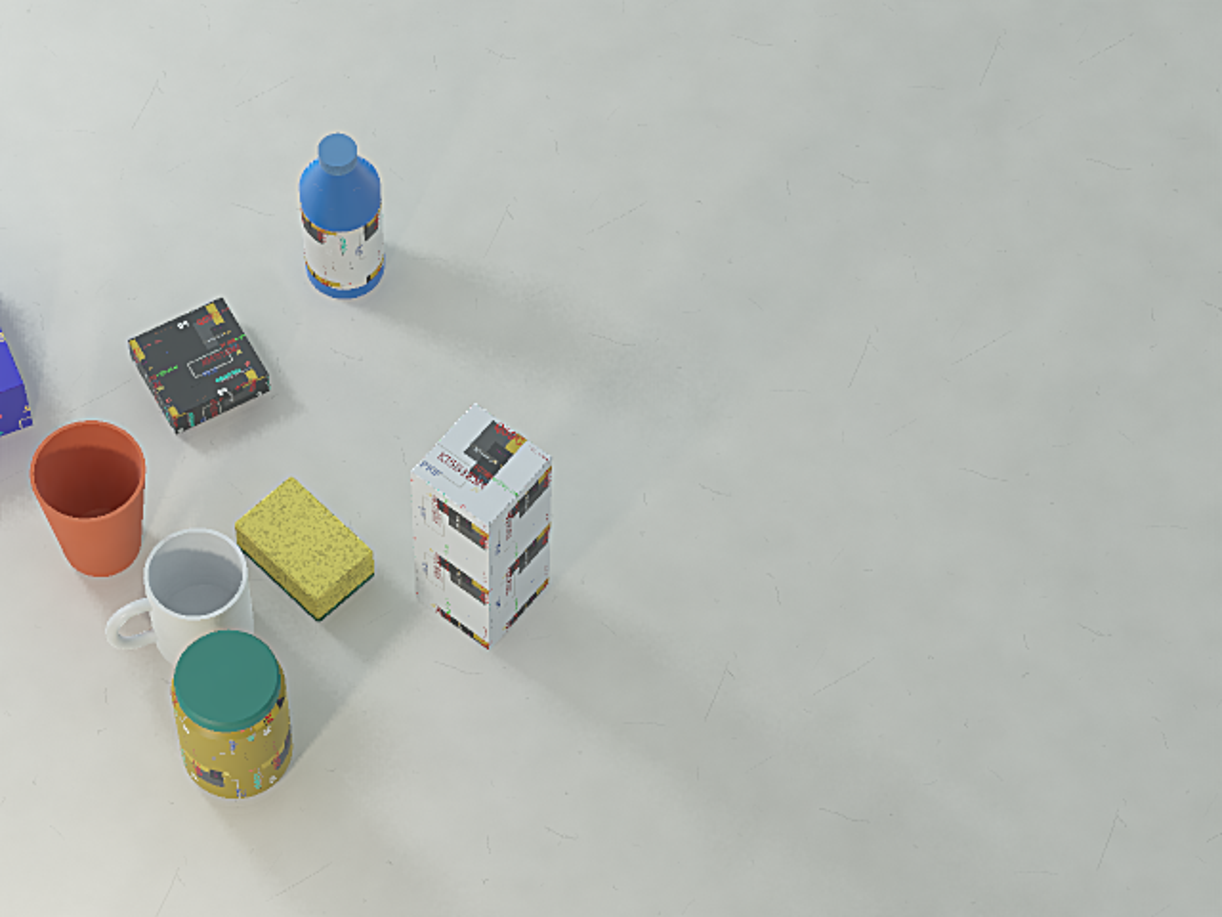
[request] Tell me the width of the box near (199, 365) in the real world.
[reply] 0.08 metres
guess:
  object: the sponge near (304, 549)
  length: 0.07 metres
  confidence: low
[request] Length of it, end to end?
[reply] 0.1 metres
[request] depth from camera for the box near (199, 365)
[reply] 2.94 metres
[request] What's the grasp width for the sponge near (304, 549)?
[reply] 0.07 metres
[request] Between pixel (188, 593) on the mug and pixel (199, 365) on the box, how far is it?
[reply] 0.19 metres
